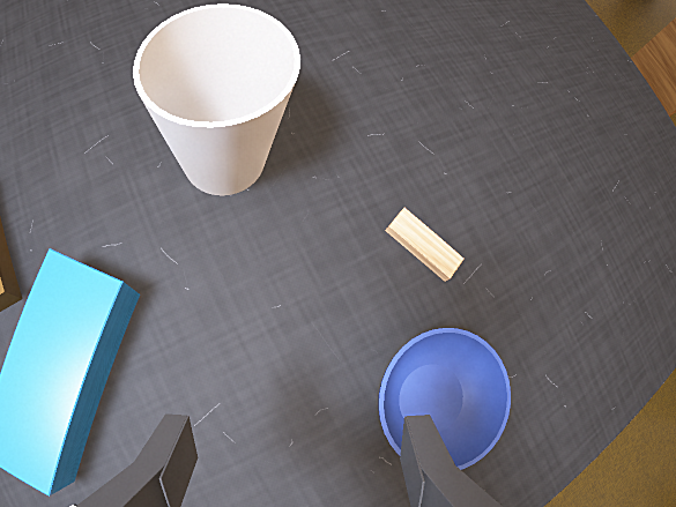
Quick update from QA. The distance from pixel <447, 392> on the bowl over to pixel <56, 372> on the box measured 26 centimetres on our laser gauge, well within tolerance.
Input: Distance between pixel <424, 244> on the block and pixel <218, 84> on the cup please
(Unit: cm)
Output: I get 18.6 centimetres.
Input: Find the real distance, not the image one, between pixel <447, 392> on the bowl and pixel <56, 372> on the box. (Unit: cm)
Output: I get 26 centimetres.
